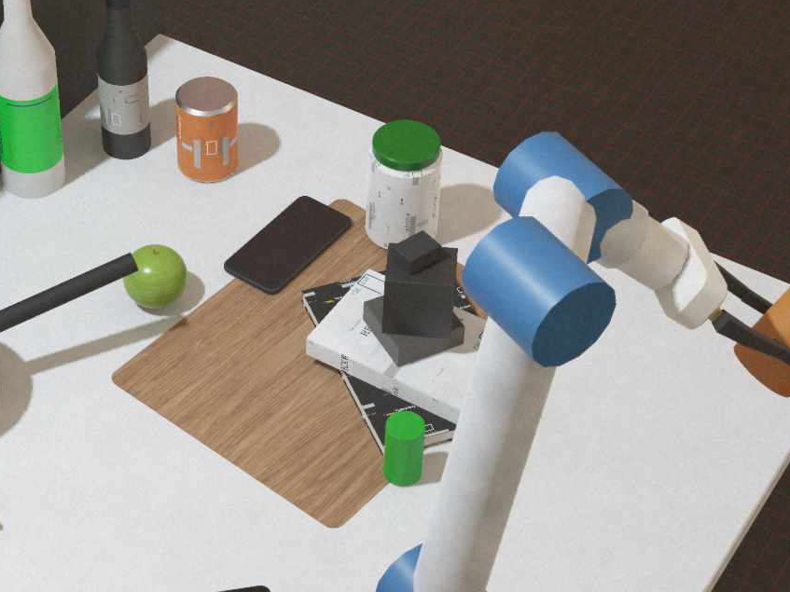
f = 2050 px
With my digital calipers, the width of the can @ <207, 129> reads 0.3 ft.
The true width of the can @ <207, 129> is 0.3 ft.
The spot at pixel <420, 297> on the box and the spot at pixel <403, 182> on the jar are 0.8 ft apart.
